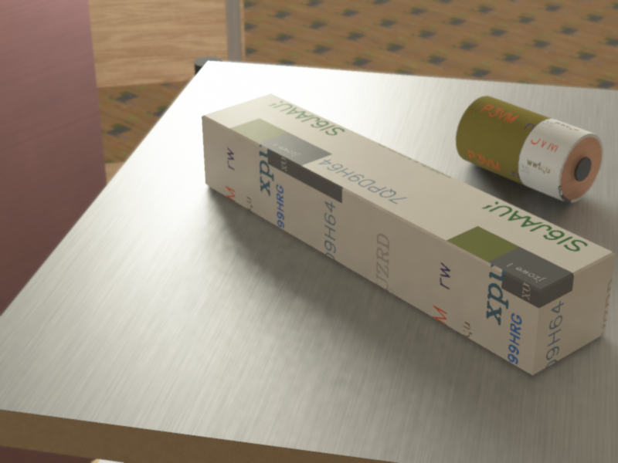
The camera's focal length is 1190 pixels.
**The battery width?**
Probably around 3.2 cm.

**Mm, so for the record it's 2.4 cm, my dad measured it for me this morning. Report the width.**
2.4 cm

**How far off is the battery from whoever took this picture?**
Depth: 40.2 cm.

